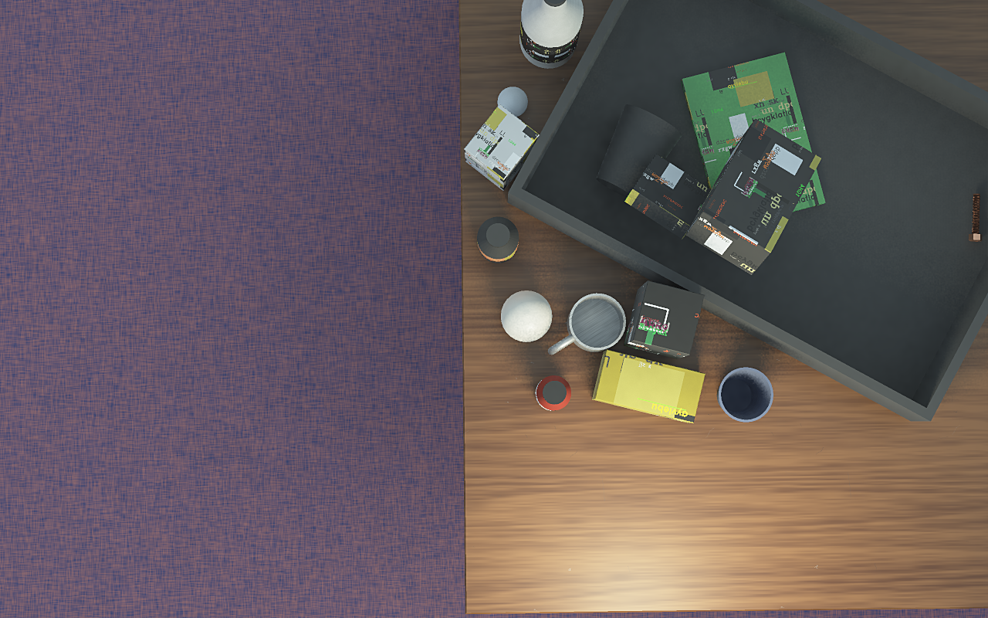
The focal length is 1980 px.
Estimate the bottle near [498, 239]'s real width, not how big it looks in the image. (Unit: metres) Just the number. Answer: 0.05
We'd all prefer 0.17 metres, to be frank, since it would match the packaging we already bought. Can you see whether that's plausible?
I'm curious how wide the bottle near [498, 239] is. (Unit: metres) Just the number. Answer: 0.05
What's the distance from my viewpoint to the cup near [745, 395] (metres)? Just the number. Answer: 2.58
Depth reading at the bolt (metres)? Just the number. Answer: 2.59
